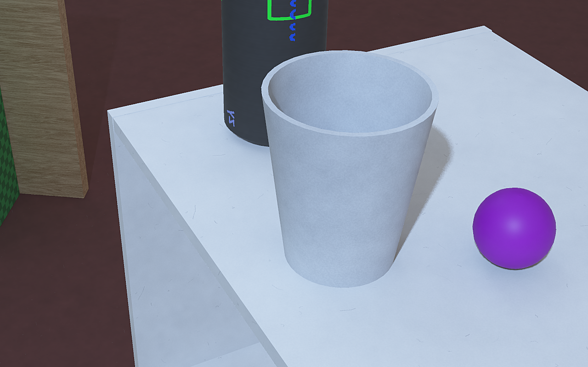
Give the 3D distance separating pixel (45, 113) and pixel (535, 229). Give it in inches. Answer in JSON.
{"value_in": 95.9}
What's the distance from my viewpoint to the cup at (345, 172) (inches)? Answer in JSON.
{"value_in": 15.2}
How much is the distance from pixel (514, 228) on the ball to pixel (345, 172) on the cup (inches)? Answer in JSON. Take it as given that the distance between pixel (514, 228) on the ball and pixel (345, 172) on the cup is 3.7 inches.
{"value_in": 3.7}
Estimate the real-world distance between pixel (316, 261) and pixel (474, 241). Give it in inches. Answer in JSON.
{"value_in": 3.6}
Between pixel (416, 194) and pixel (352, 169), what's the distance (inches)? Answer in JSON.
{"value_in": 4.9}
